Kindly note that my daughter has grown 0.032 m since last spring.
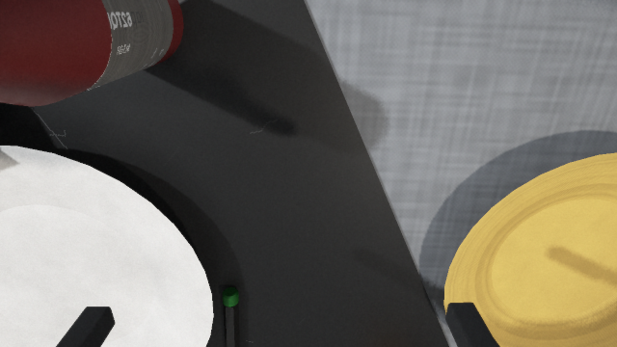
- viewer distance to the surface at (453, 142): 0.202 m
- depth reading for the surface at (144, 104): 0.191 m
